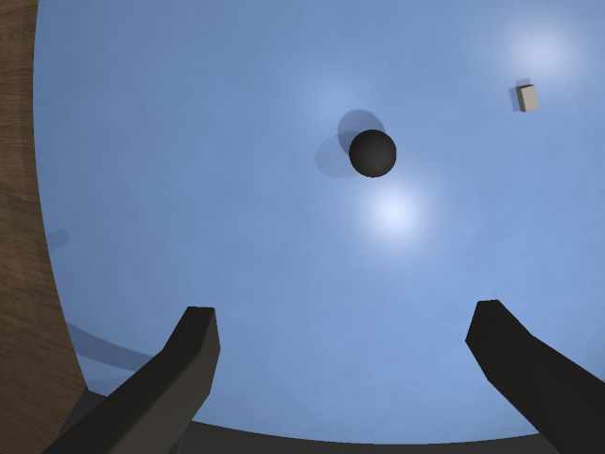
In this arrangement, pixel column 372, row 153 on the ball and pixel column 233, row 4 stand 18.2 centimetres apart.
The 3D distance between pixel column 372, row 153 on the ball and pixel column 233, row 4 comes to 18.2 centimetres.
